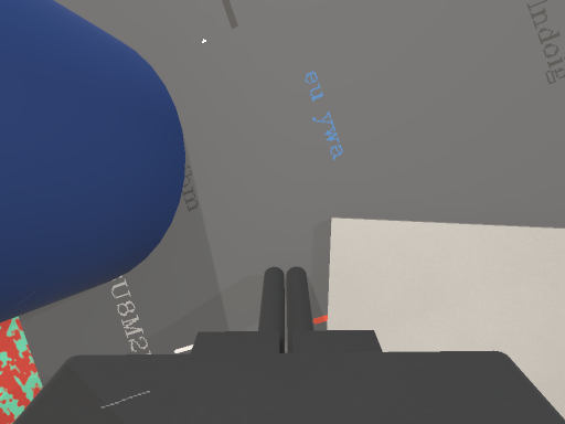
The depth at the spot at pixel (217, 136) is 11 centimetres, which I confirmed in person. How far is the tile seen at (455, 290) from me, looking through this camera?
~10 centimetres
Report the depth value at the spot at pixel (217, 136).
11 centimetres
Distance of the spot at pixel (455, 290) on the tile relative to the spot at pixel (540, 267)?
~2 centimetres
